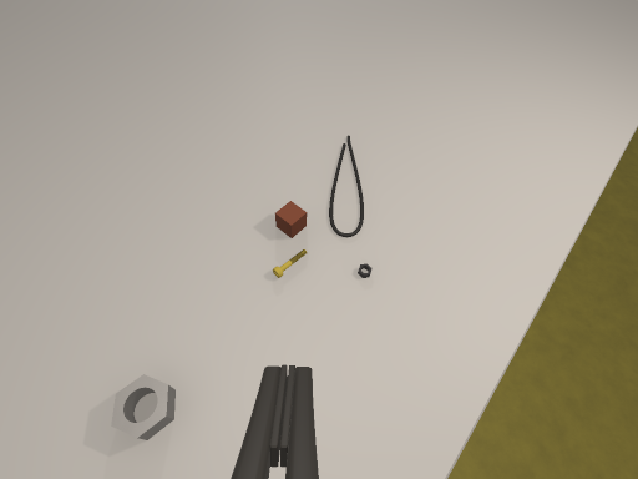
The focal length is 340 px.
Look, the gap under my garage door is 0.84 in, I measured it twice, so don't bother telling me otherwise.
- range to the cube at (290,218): 14.2 in
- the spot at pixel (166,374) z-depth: 11.4 in
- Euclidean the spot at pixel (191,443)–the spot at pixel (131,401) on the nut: 2.3 in
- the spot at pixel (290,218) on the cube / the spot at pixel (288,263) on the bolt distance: 1.9 in
